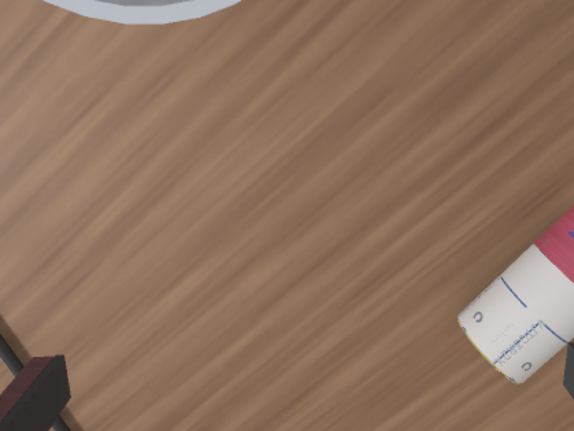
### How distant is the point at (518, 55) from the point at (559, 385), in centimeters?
13.9 cm.

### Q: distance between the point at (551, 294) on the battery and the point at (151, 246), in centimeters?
14.5 cm.

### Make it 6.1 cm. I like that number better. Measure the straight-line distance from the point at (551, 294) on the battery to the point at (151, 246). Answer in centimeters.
14.5 cm.

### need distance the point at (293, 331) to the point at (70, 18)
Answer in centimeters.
13.9 cm.

